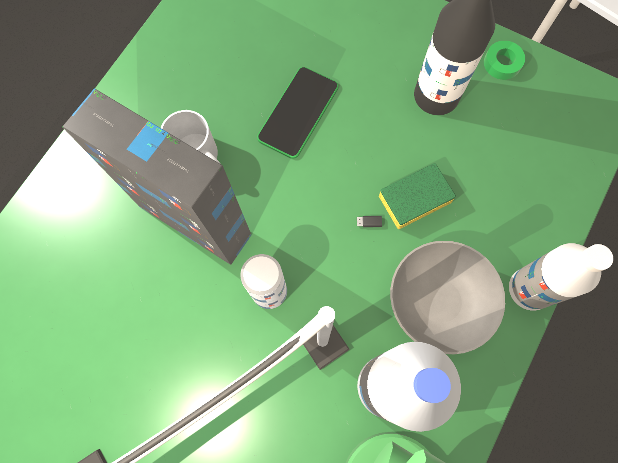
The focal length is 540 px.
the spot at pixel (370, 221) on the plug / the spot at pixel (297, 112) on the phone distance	0.217 m
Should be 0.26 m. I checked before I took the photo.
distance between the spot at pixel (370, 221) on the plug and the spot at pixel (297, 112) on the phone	0.26 m
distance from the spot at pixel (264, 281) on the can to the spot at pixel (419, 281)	0.307 m
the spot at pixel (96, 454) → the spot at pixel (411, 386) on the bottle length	0.576 m
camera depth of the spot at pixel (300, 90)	1.079 m
